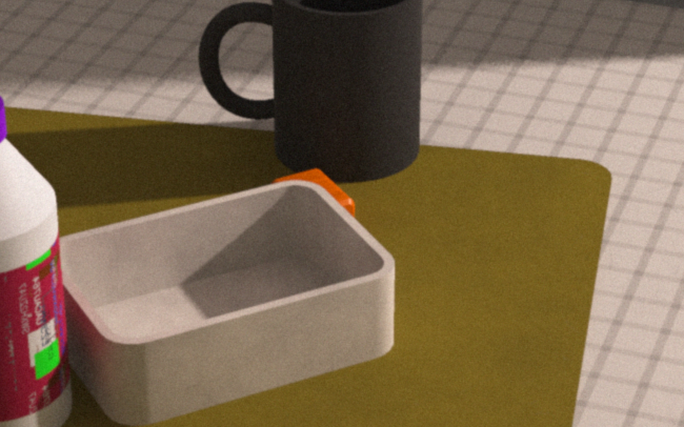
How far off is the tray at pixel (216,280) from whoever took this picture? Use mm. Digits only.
999
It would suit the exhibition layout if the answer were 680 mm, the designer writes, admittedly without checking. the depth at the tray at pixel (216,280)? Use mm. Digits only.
999
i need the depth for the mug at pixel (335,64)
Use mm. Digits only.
1049
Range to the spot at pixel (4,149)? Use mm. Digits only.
852
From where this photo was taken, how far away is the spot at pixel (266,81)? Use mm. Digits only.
1178
